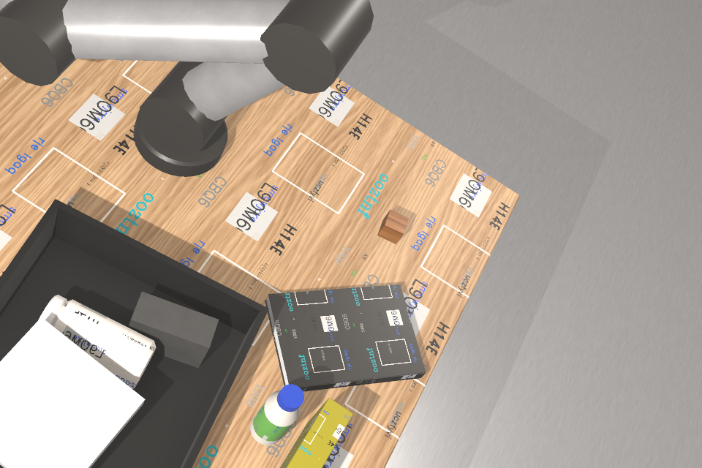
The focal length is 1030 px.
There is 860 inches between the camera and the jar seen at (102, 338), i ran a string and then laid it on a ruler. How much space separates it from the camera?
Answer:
About 47.9 inches, going by the photo. Is 860 inches a typo?
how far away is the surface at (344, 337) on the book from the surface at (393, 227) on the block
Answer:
7.8 inches
